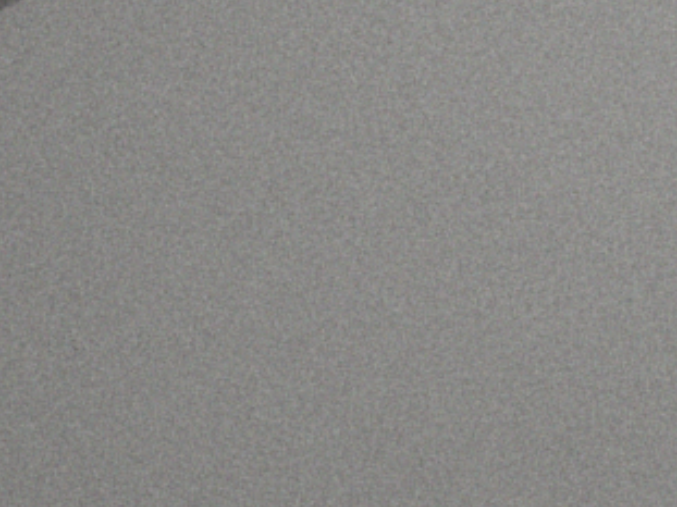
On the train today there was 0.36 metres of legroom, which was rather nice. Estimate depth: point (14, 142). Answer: 0.278 metres
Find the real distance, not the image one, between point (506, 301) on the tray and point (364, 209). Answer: 0.04 metres
